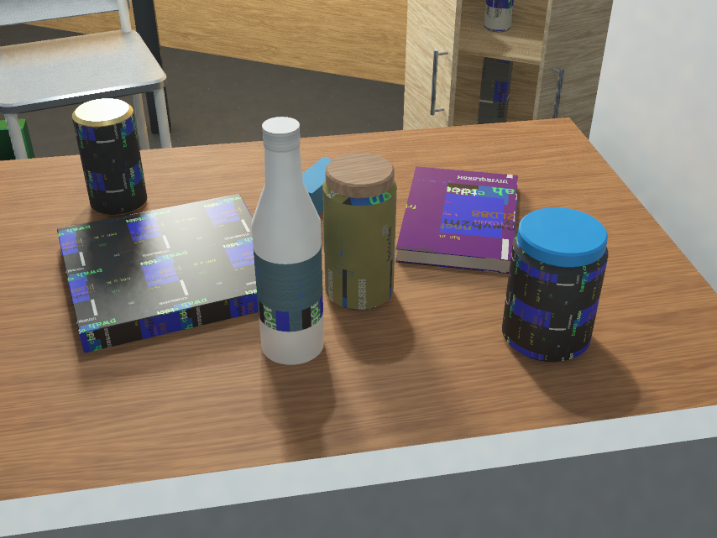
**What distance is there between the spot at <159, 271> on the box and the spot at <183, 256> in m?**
That's roughly 0.033m.

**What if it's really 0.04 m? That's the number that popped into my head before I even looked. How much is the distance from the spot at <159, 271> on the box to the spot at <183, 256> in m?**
Looks like 0.033m.

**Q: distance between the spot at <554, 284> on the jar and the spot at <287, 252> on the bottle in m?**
It's about 0.233m.

